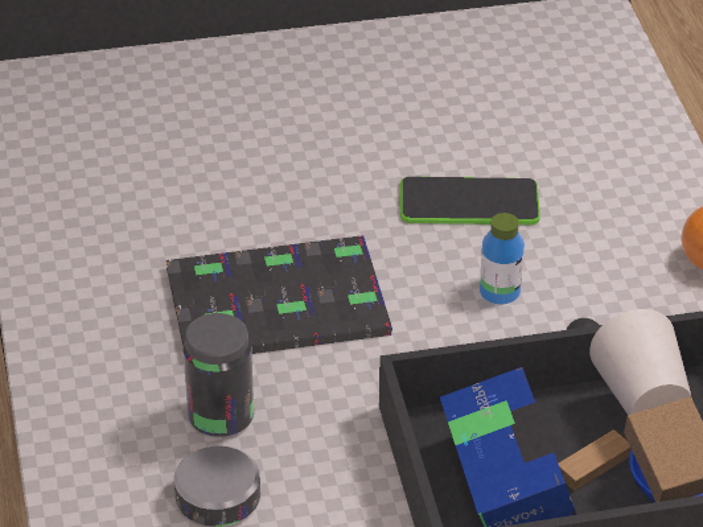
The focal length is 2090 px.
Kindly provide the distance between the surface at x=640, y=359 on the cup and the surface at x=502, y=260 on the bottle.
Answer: about 0.24 m
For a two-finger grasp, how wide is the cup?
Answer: about 0.08 m
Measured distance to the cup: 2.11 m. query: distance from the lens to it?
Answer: 2.11 m
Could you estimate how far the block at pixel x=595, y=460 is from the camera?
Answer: about 2.13 m
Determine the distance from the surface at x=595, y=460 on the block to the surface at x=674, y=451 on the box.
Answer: about 0.11 m
